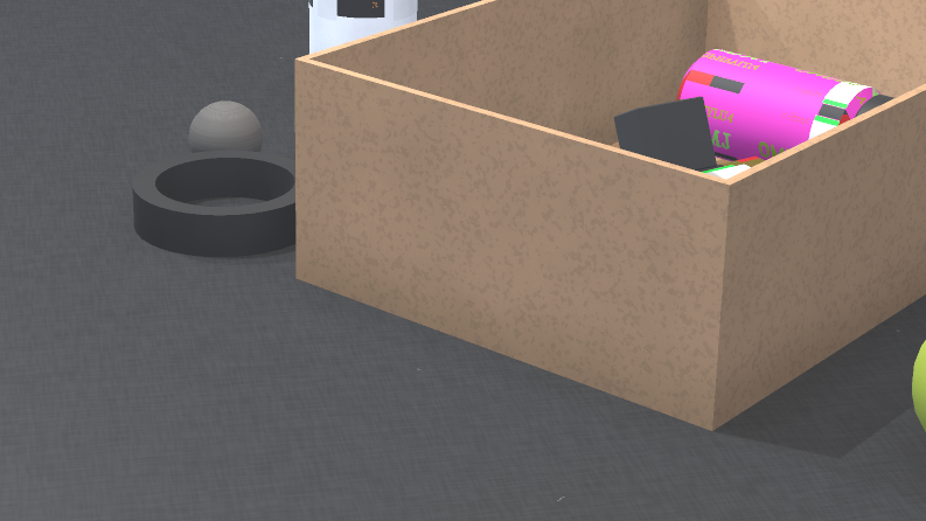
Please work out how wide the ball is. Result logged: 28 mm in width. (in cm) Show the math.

Physical size ~ 2.8 cm (your figure)
So the width is 2.8 cm.
